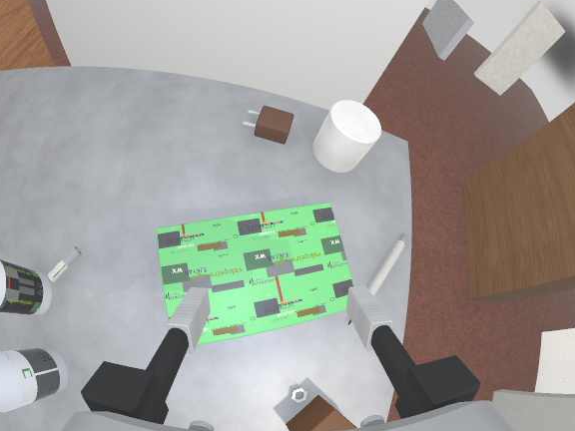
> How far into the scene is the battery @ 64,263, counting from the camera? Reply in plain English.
Roughly 17.9 cm from the viewpoint.
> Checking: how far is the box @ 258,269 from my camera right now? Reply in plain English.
Estimated at 19.2 cm.
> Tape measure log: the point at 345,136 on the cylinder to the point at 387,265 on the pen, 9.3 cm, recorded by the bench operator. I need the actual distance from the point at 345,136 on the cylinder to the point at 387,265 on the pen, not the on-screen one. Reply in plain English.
9.3 cm
